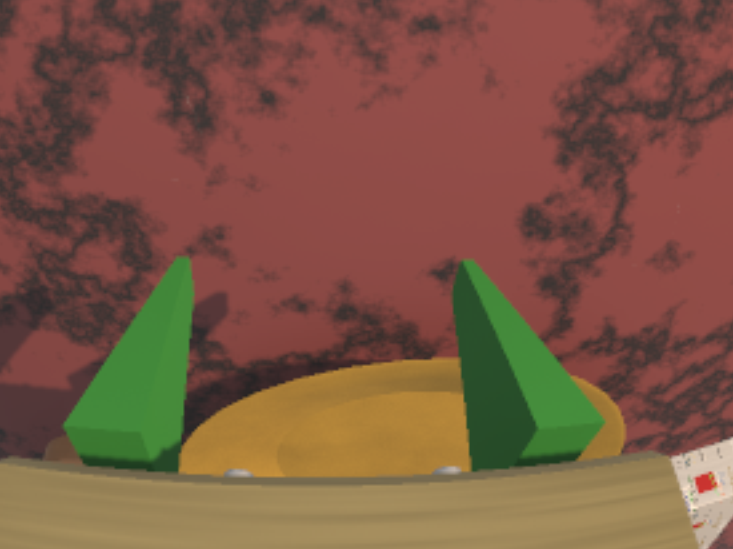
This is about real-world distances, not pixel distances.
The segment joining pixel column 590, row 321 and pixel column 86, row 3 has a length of 229 mm.
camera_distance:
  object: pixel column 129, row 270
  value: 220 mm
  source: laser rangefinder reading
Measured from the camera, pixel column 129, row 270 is 220 mm away.
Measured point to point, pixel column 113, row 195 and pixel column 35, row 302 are 76 mm apart.
